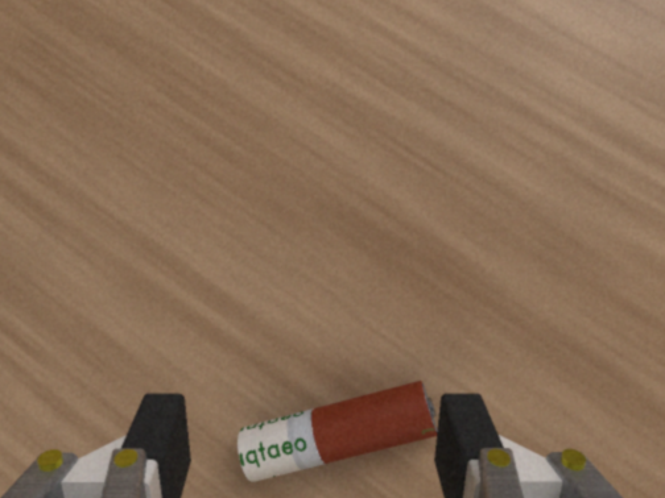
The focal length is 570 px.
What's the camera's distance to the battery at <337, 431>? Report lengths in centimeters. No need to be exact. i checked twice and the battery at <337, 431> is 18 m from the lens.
That 18 m doesn't fit this picture. I'd estimate 18 centimeters.

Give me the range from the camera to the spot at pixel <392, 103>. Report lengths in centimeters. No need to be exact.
20 centimeters.

